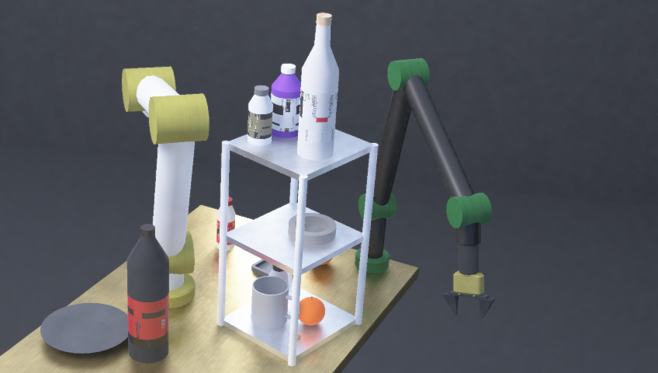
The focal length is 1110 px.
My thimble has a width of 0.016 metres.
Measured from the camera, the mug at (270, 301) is 2.51 metres away.
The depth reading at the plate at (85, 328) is 2.51 metres.
